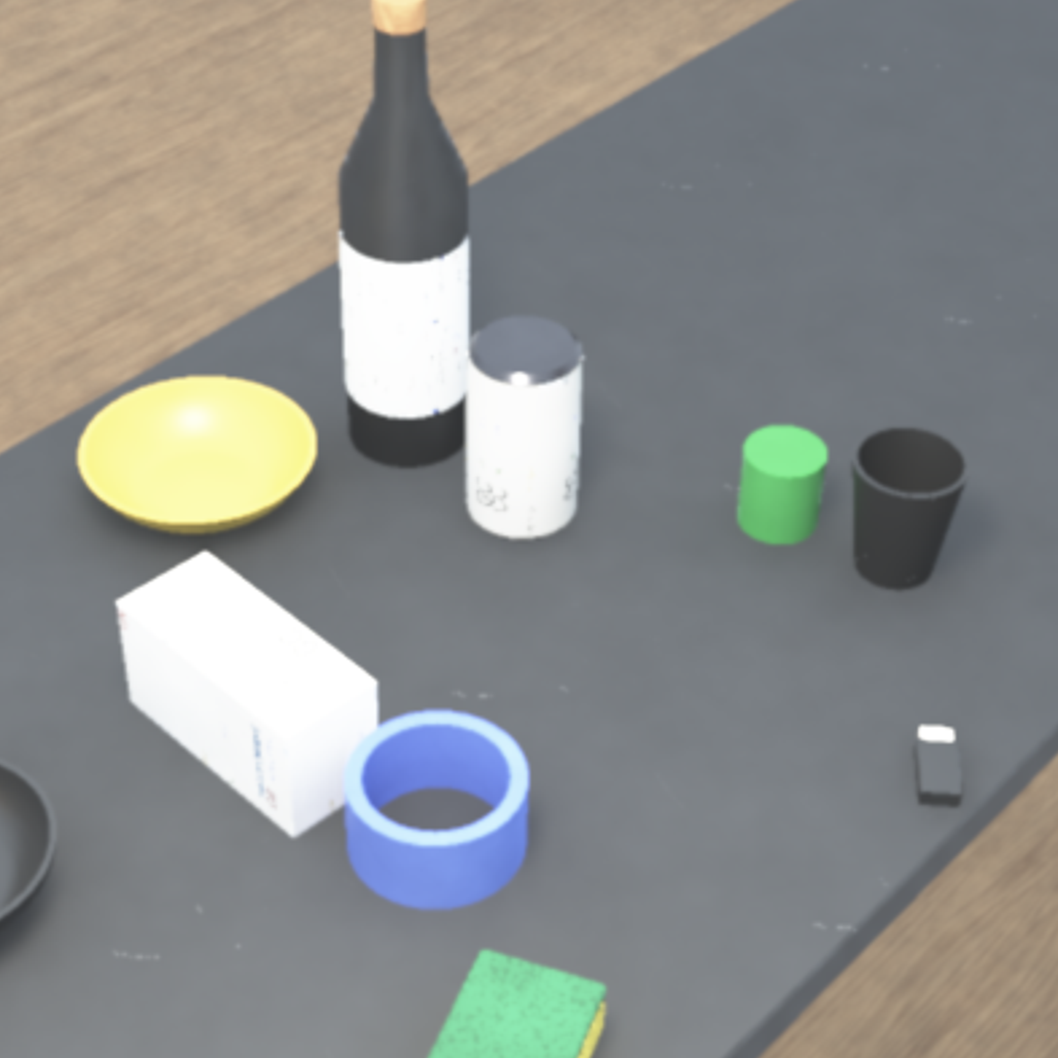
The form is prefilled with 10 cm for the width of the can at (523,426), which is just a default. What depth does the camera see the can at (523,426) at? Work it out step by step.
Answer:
Real size ≈ 6.2 cm
Edges: (469, 426), (577, 426)
Size in pixels = 577 - 469 = 108 px
Focal length ≈ 2250 px
Depth = focal length * real size / size in pixels = 2250 * 6.2 / 108 = 129.2 cm
